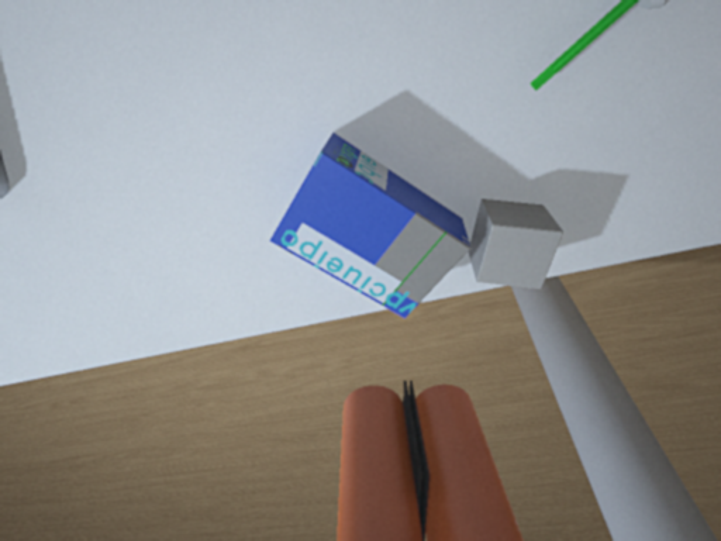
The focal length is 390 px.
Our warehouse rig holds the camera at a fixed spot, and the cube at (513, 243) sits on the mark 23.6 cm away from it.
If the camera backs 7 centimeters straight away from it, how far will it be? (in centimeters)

30.6 centimeters

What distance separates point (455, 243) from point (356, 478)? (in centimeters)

17.7 centimeters

